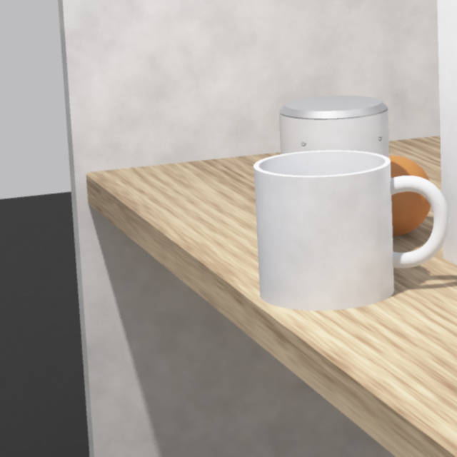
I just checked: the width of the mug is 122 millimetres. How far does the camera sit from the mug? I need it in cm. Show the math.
Real size = 12.2 cm (given)
Edge pixels: (257, 233), (448, 224)
Size in pixels = √((448 − 257)² + (233 − 224)²) = 191 px
Focal length ≈ 1800 px
Depth = focal length × real size ÷ size in pixels = 1800 × 12.2 ÷ 191 = 115.0 cm
